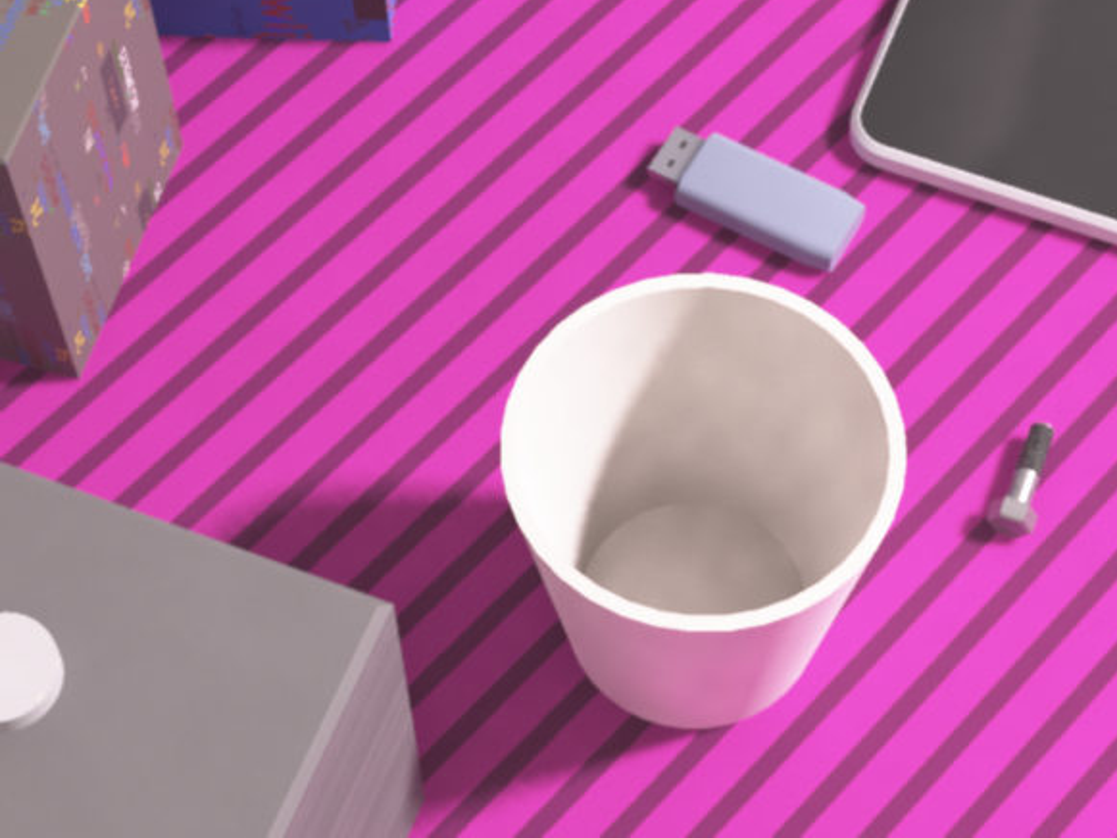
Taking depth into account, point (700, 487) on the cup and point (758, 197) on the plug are 0.08 m apart.
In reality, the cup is 0.08 m wide.
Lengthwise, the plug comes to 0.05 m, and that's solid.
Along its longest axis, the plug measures 0.05 m.
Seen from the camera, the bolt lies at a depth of 0.6 m.
